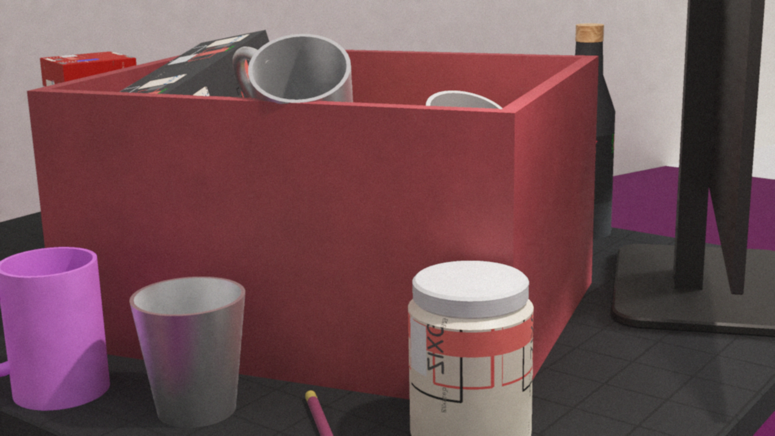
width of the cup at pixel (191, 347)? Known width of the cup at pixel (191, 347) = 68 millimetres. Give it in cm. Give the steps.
Physical size: about 6.8 cm (from the question)
There's nothing to calculate: the width is 6.8 cm.
